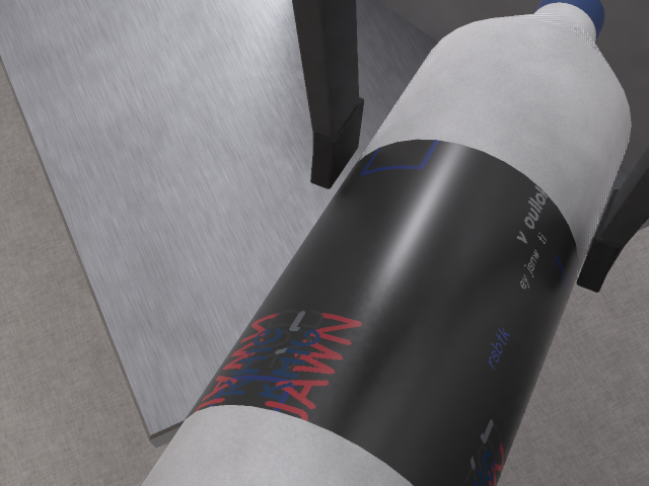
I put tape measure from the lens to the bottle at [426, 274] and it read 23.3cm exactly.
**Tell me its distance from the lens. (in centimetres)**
23.3cm.

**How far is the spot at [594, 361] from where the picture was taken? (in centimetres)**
About 103.5cm.

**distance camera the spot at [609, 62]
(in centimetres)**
About 47.3cm.

